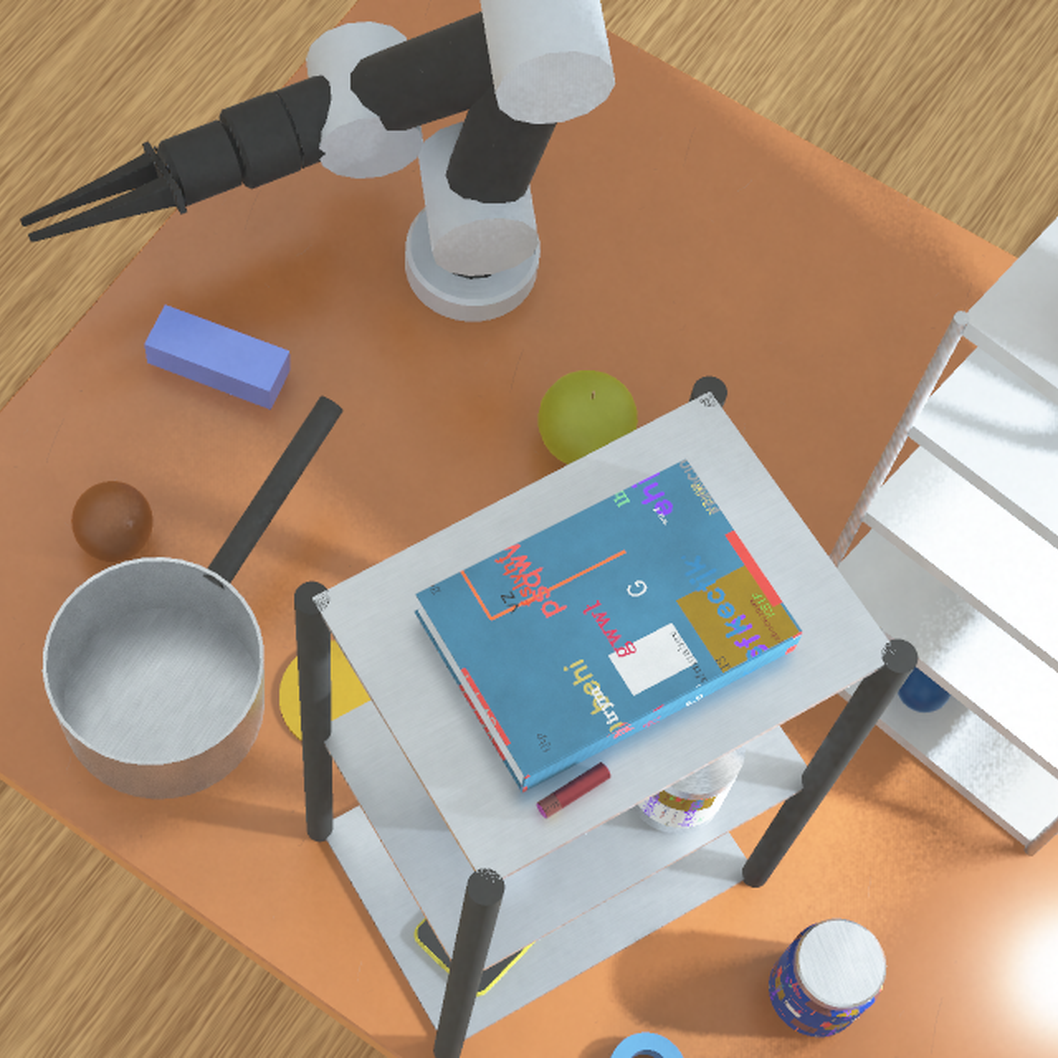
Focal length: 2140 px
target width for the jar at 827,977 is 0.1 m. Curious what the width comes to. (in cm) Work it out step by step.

Distance ≈ 152.9 cm
Endpoints: (793, 943), (862, 1012)
Size in the image = √((862 - 793)² + (1012 - 943)²) = 98 px
Actual size = distance × size in the image / focal length = 152.9 × 98 / 2140 = 7.0 cm
